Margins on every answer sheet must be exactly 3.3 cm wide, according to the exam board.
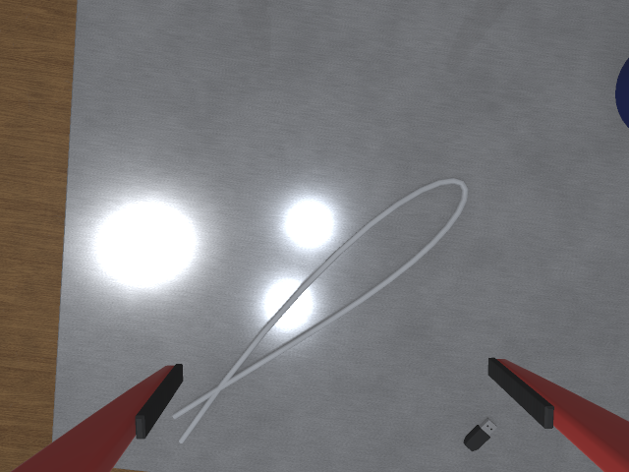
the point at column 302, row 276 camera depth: 37 cm
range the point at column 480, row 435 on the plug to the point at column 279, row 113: 36.5 cm
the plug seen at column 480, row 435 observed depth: 38.6 cm
